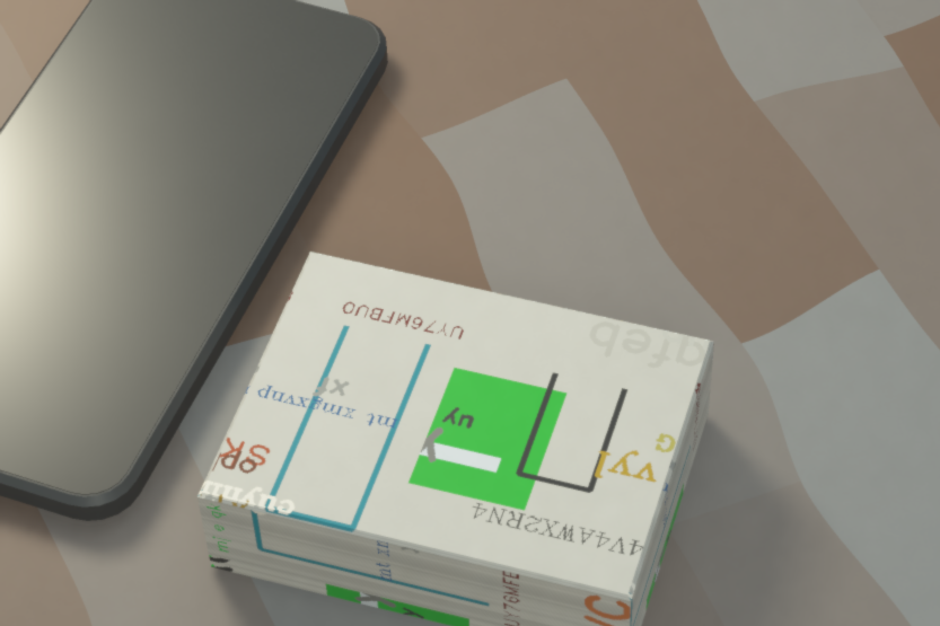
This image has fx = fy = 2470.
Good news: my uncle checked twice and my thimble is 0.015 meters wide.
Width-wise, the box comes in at 0.09 meters.
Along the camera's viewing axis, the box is 0.49 meters out.
